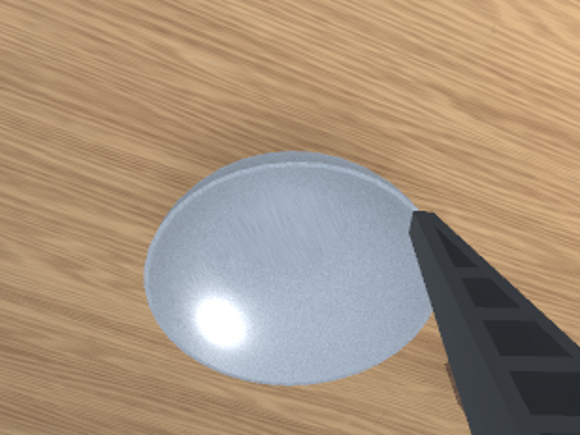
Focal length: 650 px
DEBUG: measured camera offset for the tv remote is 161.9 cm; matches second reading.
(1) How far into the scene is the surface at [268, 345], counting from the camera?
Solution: 48.6 cm
